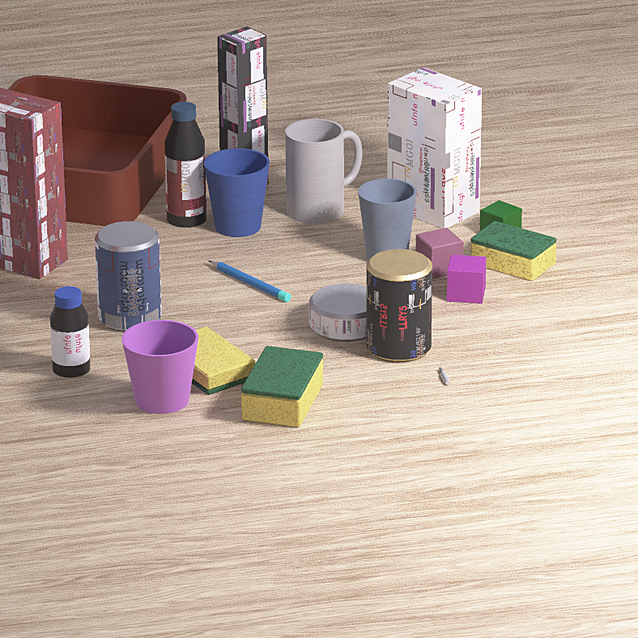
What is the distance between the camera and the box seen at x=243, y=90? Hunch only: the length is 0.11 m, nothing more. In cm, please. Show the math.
Actual size ≈ 15.0 cm
Opposite edges: (241, 28), (244, 147)
Apparent size = sqrt((244 - 241)^2 + (147 - 28)^2) = 119 px
Focal length ≈ 3250 px
Depth = focal length * actual size / apparent size = 3250 * 15.0 / 119 = 409.7 cm
